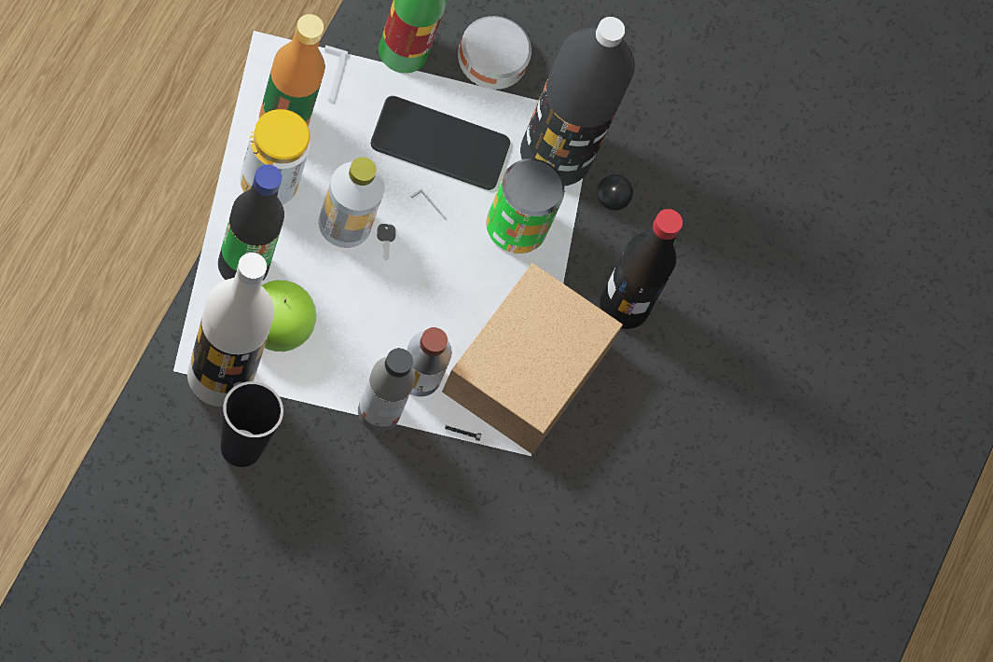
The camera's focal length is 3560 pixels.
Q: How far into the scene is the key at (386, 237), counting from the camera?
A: 4.17 m
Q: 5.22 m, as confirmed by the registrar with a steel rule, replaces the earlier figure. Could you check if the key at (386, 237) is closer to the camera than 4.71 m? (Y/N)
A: N
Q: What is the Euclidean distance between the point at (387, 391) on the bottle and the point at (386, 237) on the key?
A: 0.33 m
